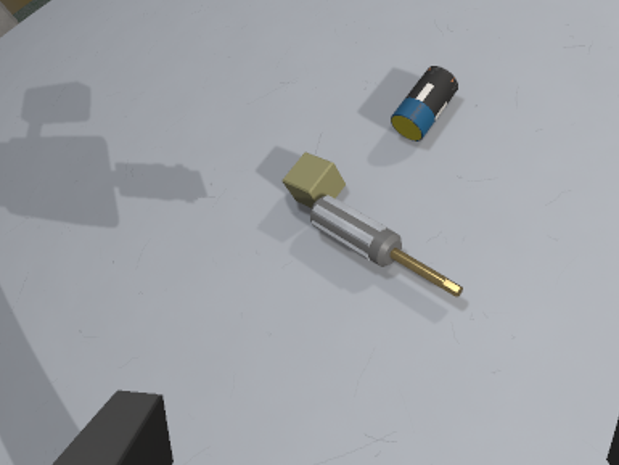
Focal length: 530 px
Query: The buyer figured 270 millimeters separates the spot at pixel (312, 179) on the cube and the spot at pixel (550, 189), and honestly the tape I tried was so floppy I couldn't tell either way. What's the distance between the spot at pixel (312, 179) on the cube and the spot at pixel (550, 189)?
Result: My estimate is 148 millimeters.
